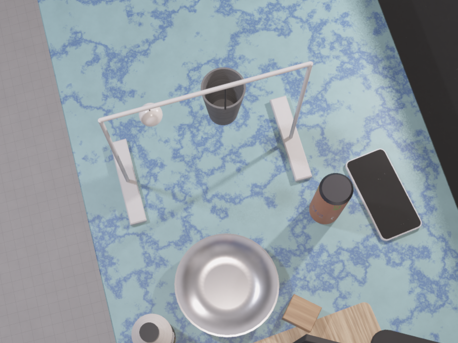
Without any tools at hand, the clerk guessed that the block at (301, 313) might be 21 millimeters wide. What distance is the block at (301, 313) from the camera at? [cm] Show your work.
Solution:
Physical size ≈ 5.1 cm
Edges: (287, 306), (316, 320)
Size in the image = √((316 − 287)² + (320 − 306)²) = 32 px
Focal length ≈ 680 px
Depth = focal length × physical size / size in the image = 680 × 5.1 / 32 = 108.4 cm
